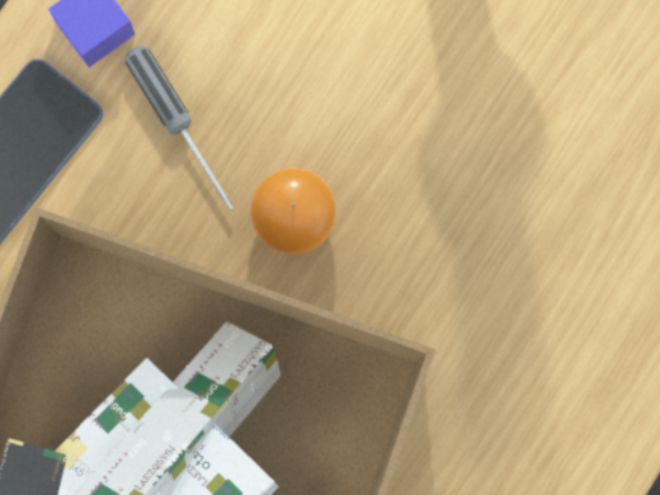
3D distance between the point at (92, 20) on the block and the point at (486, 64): 0.31 metres
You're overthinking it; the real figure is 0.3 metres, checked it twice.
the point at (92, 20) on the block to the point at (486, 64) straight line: 0.3 metres
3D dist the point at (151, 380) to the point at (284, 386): 0.11 metres
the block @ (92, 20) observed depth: 1.3 metres
